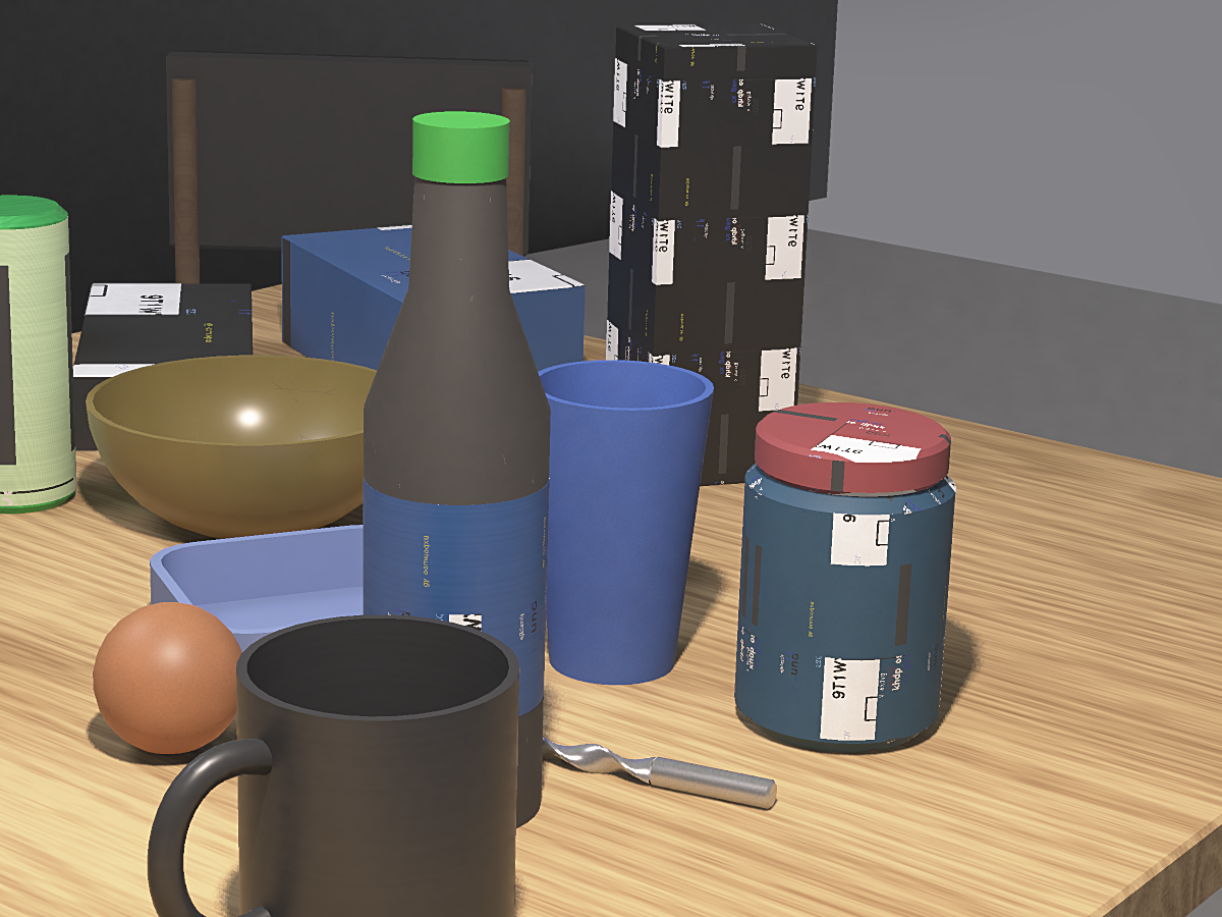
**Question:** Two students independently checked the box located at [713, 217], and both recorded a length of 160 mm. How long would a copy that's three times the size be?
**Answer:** It works out to 480 mm.

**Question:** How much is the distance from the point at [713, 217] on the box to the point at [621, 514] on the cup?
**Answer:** It comes to 197 mm.

